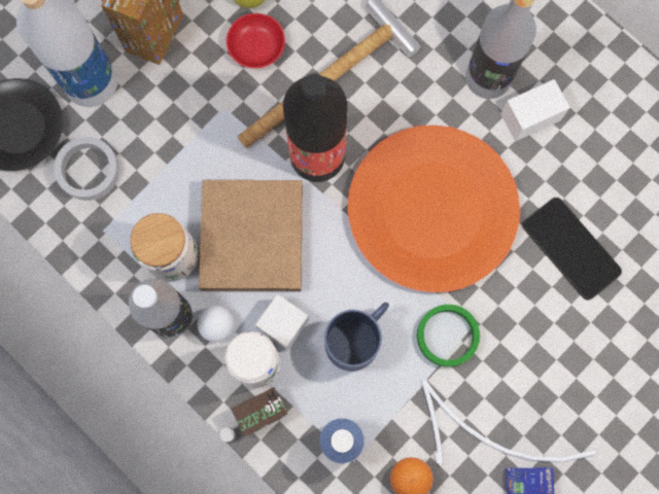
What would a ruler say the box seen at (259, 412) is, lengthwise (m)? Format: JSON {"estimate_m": 0.07}
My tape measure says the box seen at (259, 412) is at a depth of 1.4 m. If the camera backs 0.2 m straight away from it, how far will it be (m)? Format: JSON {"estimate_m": 1.6}
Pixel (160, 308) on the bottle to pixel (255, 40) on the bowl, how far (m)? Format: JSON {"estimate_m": 0.52}
